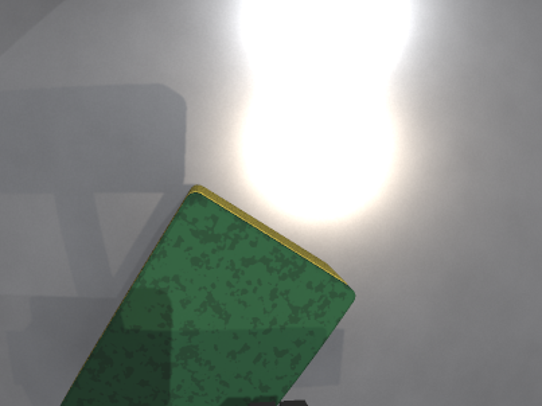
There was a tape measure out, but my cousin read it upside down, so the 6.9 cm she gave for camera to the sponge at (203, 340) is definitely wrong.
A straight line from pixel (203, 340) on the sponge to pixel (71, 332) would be 6.4 cm long.
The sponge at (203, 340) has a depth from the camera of 13.8 cm.
